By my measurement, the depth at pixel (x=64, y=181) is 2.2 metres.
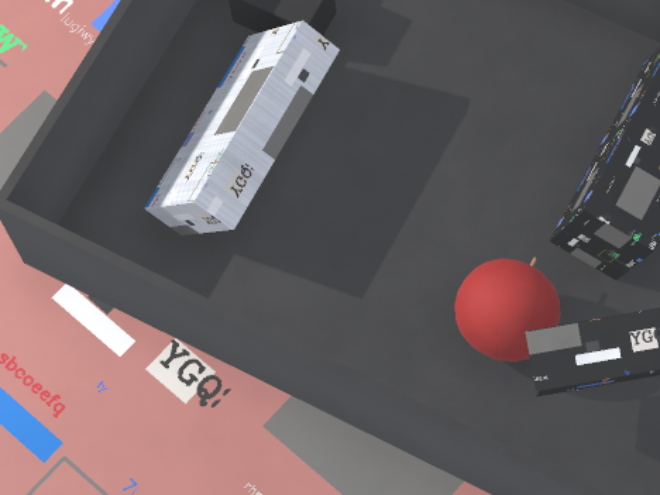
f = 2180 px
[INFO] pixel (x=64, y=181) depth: 2.2 metres.
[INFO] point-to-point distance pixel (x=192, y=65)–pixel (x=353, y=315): 0.3 metres.
